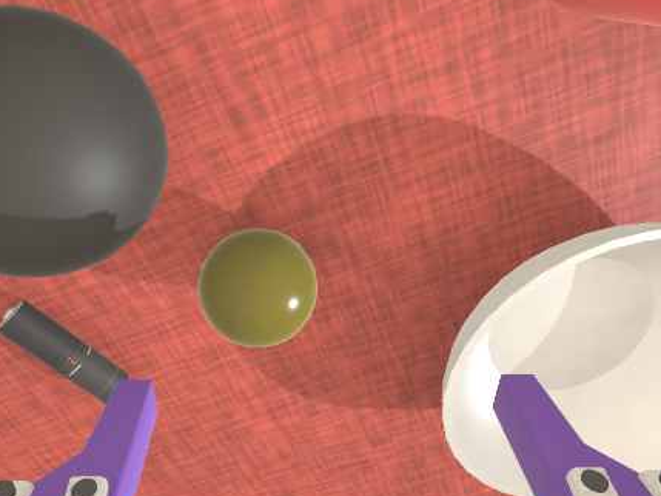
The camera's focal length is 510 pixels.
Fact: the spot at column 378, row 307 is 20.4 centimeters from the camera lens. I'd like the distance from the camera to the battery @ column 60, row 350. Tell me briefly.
The depth is 18.1 centimeters.
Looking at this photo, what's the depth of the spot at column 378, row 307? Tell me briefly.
From what you told me, 20.4 centimeters.
